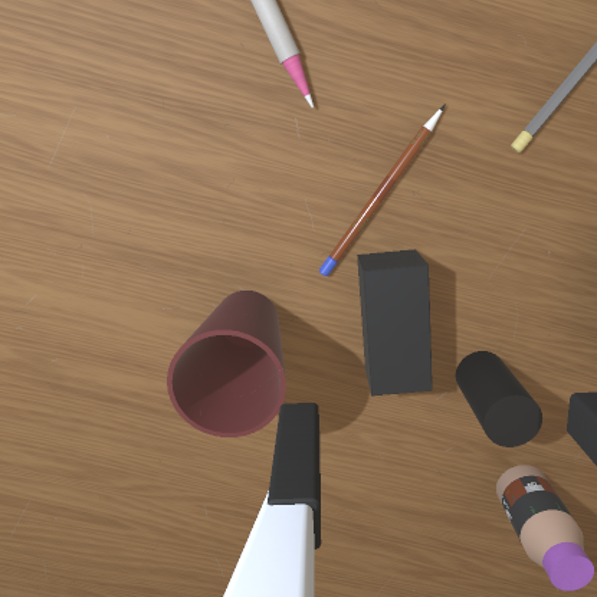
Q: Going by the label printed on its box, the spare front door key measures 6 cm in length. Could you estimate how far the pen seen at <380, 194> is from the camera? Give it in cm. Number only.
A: 38.6
